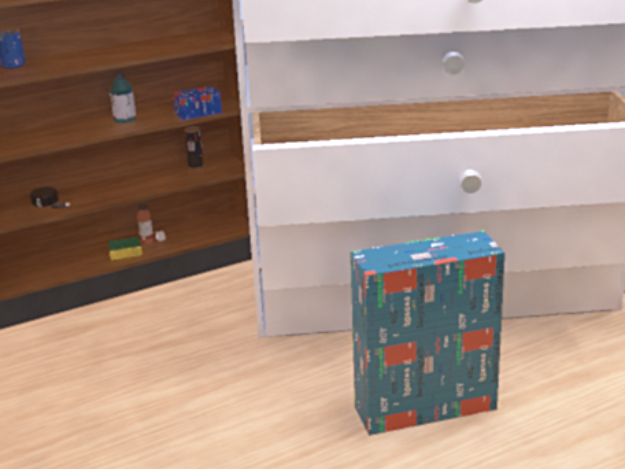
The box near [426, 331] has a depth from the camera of 113.2 centimeters.
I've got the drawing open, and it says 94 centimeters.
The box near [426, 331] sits 94 centimeters from the camera.
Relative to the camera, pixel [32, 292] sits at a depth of 252.9 centimeters.
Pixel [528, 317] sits 116.4 centimeters from the camera.
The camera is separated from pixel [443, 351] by 95.5 centimeters.
